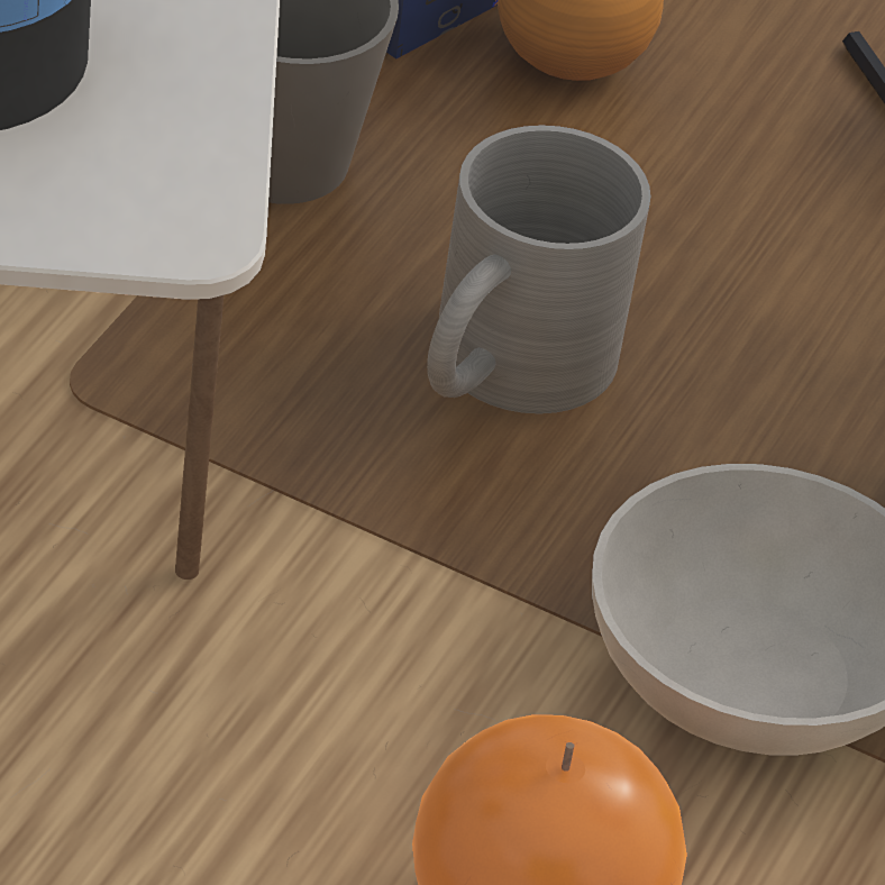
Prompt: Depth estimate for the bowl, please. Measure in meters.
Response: 1.22 m.

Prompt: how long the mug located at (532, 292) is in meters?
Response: 0.1 m.

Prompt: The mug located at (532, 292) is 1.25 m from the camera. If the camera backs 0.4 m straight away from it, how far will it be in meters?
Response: 1.65 m.

